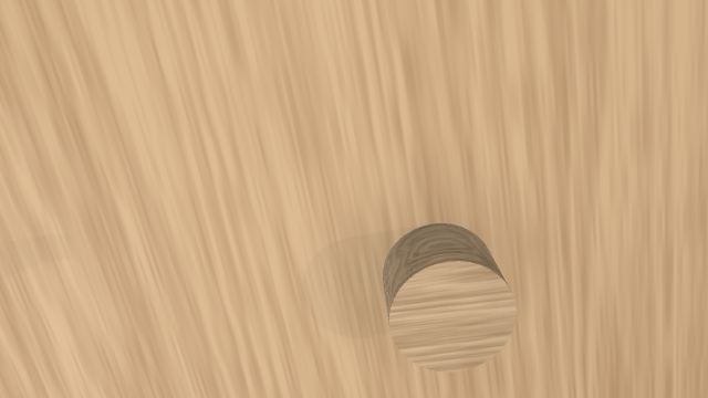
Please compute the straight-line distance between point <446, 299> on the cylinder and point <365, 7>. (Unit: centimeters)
about 12.3 cm
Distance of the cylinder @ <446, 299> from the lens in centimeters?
about 24.8 cm
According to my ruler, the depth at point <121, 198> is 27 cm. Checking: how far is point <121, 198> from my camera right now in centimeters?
27 cm
